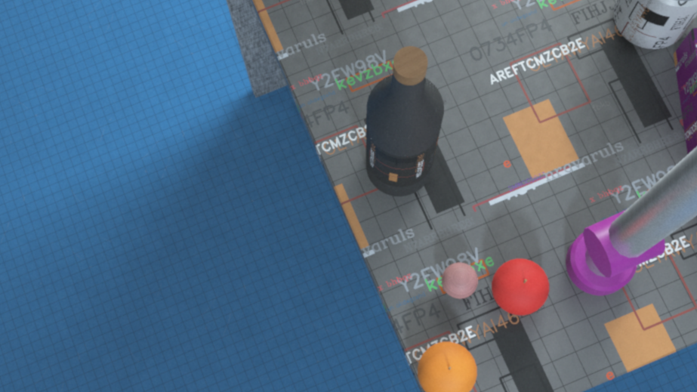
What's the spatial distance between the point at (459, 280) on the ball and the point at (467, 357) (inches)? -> 3.3 inches
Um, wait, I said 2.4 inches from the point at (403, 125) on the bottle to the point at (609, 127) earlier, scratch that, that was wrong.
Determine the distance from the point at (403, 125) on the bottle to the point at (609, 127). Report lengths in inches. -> 13.1 inches
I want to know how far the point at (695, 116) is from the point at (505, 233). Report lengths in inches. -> 9.7 inches
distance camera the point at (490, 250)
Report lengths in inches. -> 44.9 inches
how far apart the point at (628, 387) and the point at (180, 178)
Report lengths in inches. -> 35.9 inches
